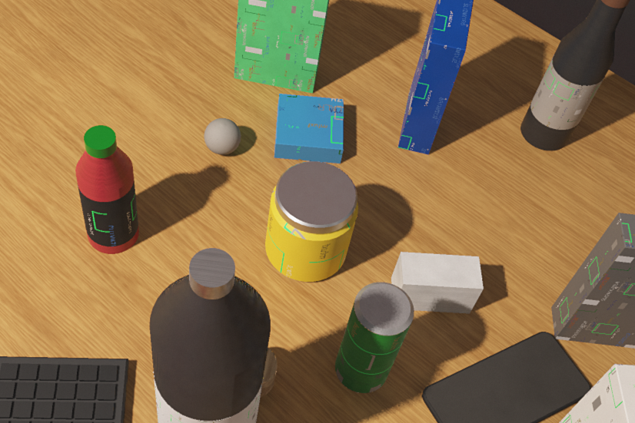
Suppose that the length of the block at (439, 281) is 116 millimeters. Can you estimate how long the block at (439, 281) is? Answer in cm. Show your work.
Actual span = 11.6 cm (given)
There's nothing to calculate: the length is 11.6 cm.
